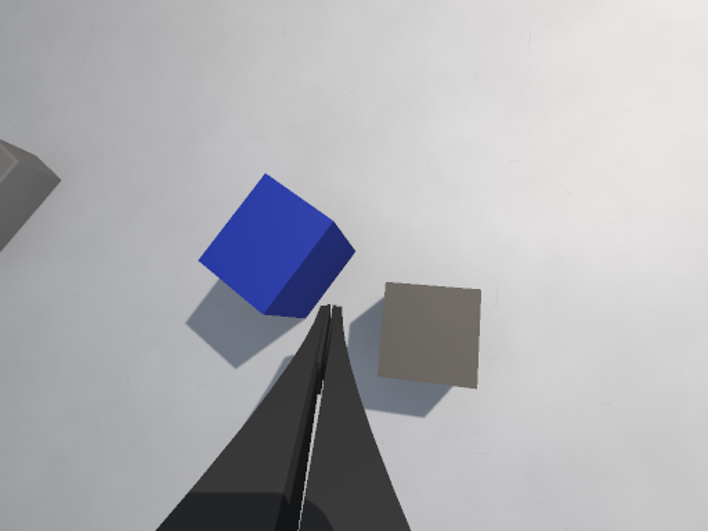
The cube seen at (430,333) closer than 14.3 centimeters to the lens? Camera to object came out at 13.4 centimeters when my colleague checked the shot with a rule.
Yes.
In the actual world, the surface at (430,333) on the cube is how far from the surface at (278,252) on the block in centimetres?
6.6 centimeters
